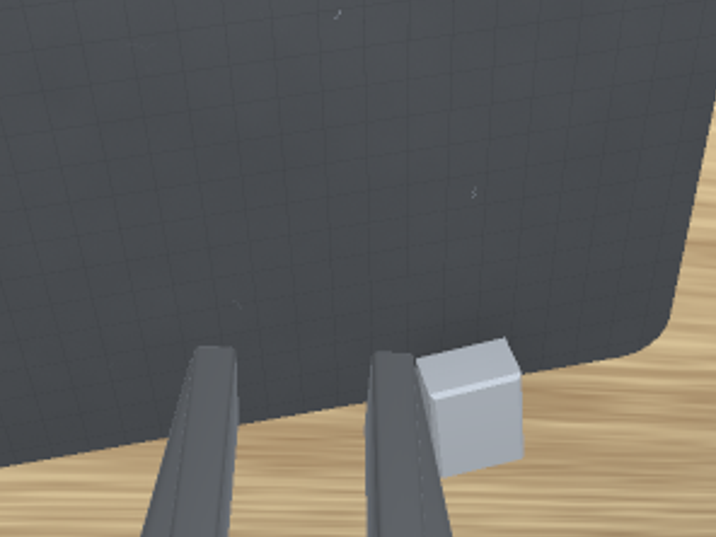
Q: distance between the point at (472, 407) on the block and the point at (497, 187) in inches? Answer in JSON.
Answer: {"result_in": 2.8}
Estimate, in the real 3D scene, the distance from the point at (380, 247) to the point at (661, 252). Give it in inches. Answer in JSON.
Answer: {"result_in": 3.6}
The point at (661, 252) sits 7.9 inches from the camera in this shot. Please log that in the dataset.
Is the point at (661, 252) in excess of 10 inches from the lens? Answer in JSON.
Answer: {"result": false}
